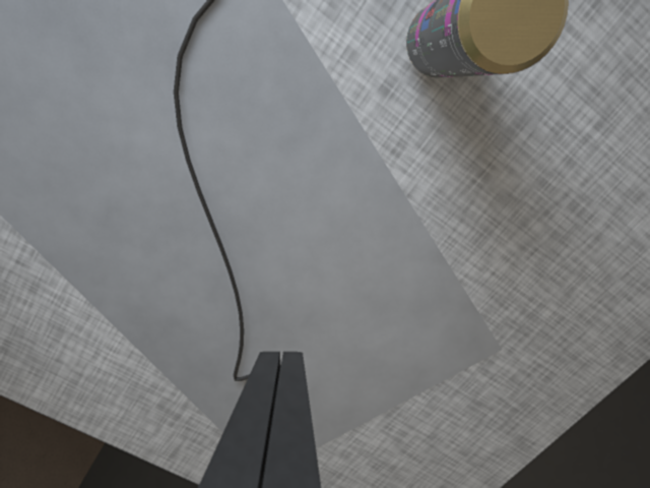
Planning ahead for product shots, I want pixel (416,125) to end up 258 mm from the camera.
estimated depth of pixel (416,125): 343 mm
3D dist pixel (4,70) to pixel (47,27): 50 mm
